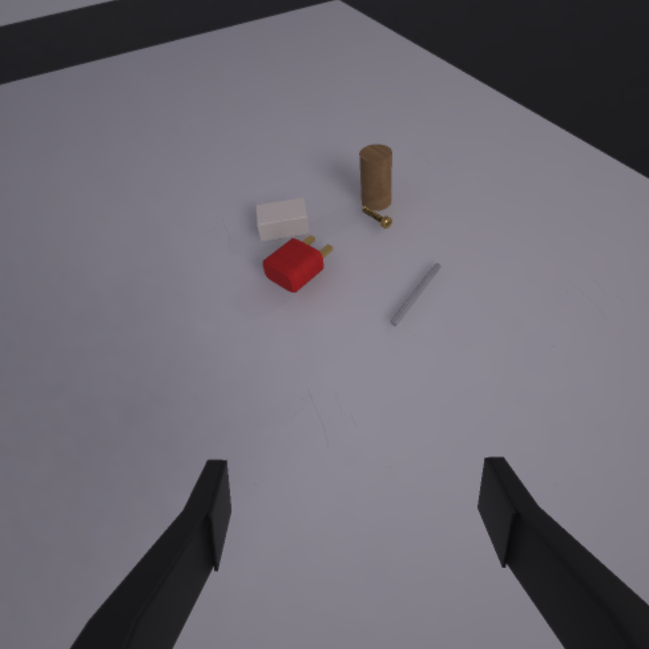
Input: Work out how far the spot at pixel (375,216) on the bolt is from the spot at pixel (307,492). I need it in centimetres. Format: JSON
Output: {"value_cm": 26.9}
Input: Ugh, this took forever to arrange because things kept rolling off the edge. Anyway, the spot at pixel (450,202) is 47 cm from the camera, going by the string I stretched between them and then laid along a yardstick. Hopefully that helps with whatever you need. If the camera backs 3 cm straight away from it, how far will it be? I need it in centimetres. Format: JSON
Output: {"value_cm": 50}
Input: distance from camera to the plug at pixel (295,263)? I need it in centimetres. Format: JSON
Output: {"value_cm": 39.8}
